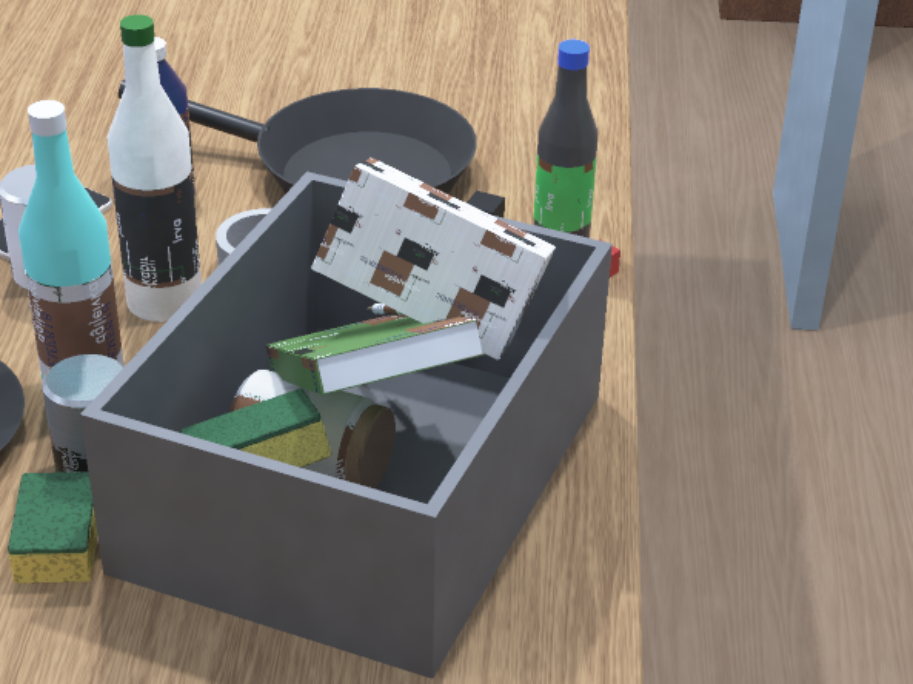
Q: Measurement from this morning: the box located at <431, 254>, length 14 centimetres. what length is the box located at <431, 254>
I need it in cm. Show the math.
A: Actual size: about 14.0 cm (from the question)
So the length is 14.0 cm.
